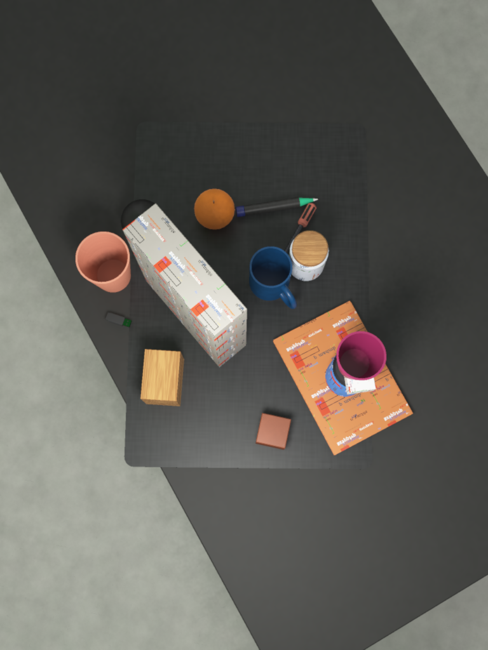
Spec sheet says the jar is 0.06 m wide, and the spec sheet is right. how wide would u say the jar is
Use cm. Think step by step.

Physical size ≈ 6.0 cm (your figure)
So the width is 6.0 cm.
